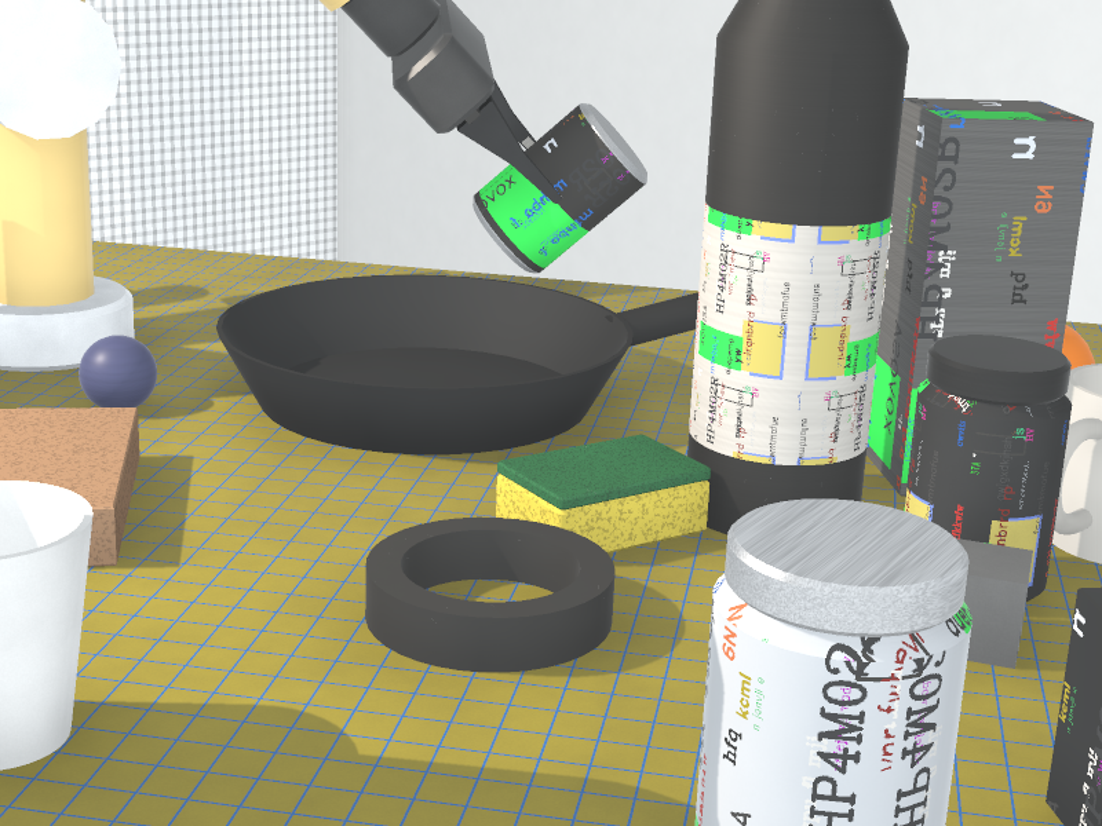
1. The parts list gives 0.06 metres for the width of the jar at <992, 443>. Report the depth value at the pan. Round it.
1.02 metres
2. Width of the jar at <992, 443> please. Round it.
0.06 metres
